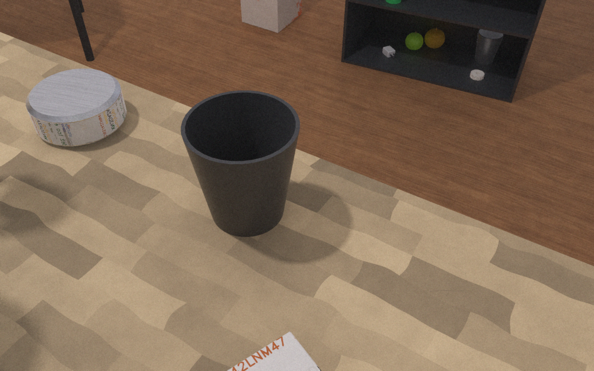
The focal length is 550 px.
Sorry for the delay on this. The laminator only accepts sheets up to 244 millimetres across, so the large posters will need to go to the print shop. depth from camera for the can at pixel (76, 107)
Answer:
492 millimetres
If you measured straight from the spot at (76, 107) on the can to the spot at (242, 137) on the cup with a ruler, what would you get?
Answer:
165 millimetres
